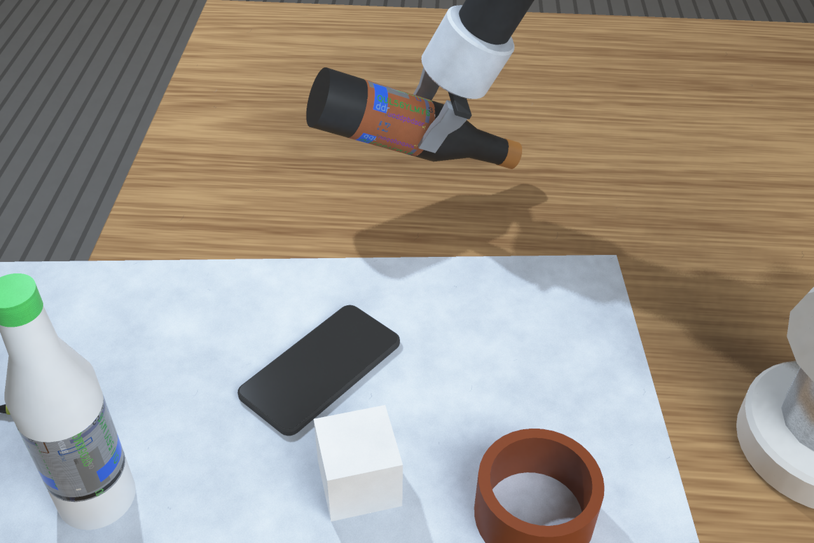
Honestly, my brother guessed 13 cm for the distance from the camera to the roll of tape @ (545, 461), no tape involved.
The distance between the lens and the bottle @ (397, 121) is 88.2 cm.
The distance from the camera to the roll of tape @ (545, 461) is 71.5 cm.
